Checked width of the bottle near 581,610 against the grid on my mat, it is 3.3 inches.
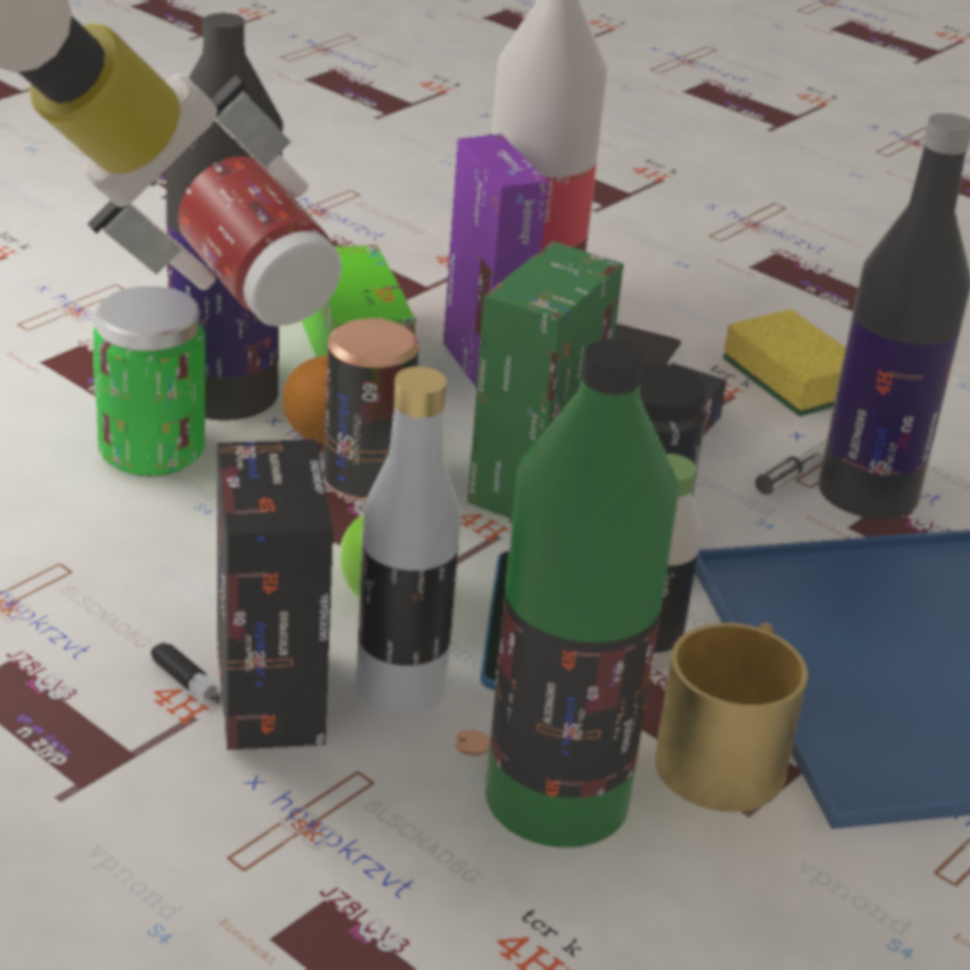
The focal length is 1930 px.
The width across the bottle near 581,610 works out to 3.3 inches.
